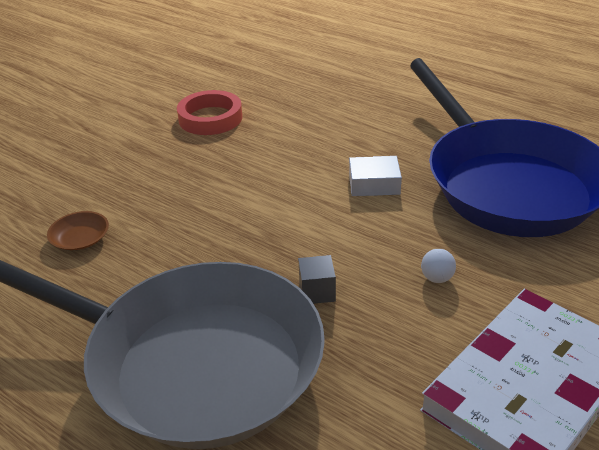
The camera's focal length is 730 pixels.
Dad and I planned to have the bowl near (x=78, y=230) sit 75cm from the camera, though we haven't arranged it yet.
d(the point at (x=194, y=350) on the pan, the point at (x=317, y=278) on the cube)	15cm
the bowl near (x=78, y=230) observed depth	95cm
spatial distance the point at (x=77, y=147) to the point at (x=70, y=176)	8cm
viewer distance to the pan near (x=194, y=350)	78cm
